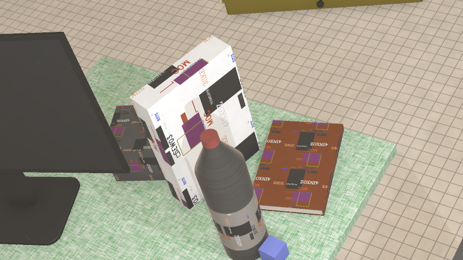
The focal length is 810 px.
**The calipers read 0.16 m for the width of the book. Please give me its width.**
0.16 m

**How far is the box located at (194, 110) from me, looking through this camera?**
1.53 m

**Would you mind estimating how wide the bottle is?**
0.09 m

